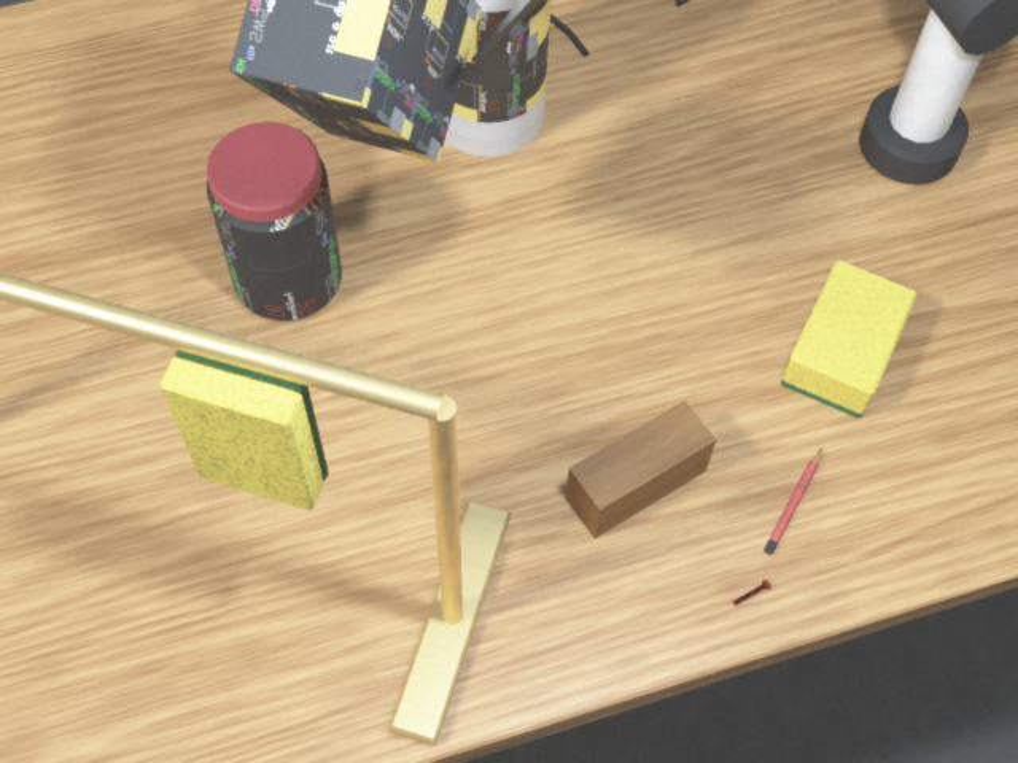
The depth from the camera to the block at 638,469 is 87.6 cm.
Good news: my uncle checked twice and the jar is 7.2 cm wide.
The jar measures 7.2 cm across.
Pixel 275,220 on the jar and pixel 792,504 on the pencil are 37.1 cm apart.
